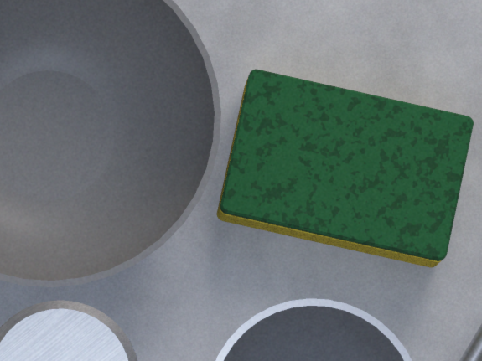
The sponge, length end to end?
approx. 10.5 cm
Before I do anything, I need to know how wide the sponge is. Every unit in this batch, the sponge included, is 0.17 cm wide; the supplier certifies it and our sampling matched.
It looks closer to 7.1 cm, so I'd double-check that 0.17 cm.
